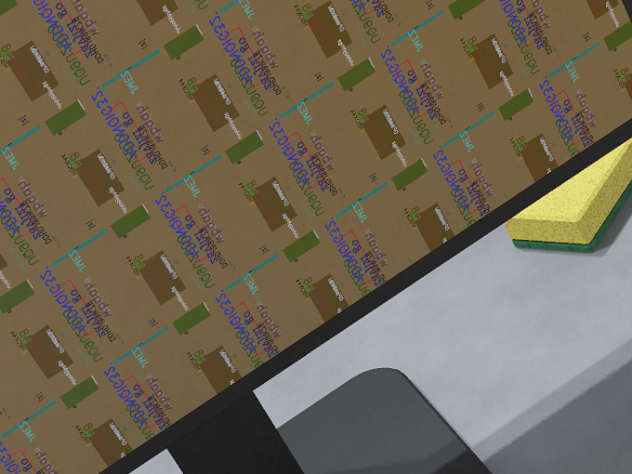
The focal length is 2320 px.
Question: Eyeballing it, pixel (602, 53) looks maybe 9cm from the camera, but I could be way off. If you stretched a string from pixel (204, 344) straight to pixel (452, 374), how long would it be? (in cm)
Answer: 19cm.

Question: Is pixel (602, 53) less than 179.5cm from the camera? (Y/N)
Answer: Y.

